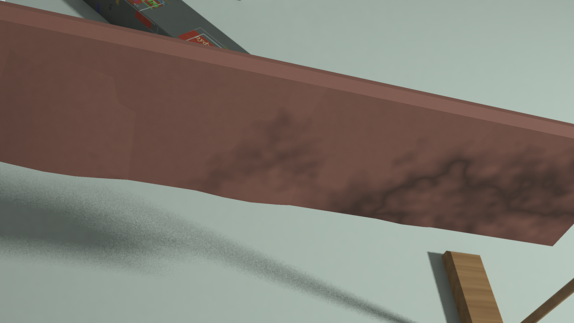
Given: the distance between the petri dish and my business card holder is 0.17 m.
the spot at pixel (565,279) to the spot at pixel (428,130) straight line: 0.326 m.
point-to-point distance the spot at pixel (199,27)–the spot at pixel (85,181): 0.177 m.
